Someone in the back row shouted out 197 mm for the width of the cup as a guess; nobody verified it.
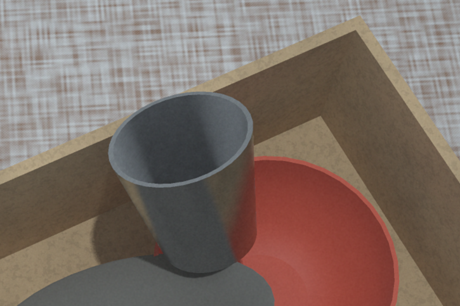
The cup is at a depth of 739 mm.
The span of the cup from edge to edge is 78 mm.
